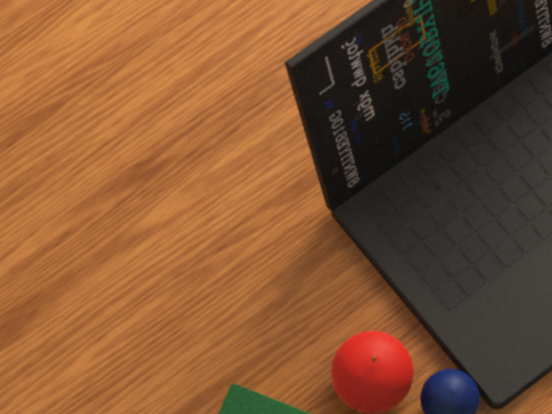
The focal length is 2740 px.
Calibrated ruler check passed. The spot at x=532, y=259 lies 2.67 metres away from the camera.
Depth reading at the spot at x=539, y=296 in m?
Depth: 2.66 metres.
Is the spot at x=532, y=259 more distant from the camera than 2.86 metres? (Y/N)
N
